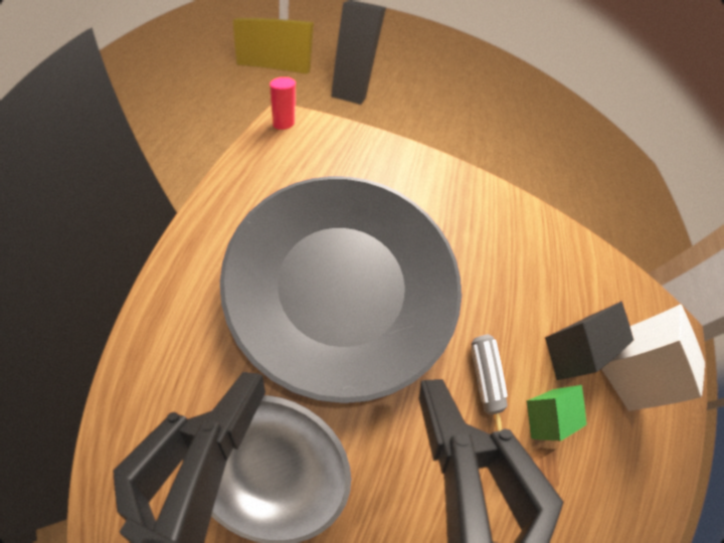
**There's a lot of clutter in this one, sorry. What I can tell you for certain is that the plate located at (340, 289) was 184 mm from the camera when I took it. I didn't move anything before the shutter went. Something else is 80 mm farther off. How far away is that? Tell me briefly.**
It works out to 264 mm.

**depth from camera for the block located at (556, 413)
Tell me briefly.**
Depth: 140 mm.

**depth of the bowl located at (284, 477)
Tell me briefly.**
Depth: 129 mm.

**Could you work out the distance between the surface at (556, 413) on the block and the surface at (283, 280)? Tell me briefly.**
It comes to 209 mm.

